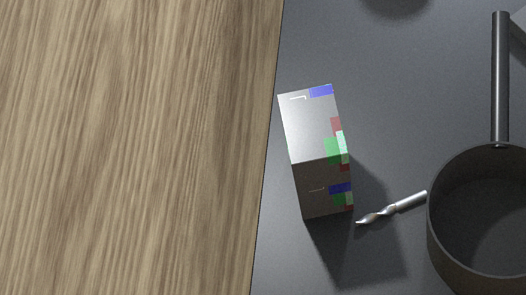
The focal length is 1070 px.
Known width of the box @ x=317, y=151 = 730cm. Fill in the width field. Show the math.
730cm can't be right, so I'll go by the picture.
Depth: about 117.9 cm
Endpoints: (289, 157), (346, 145)
Size in the image = sqrt((346 - 289)^2 + (157 - 145)^2) = 58 px
Actual size = depth * size in the image / focal length = 117.9 * 58 / 1070 = 6.4 cm
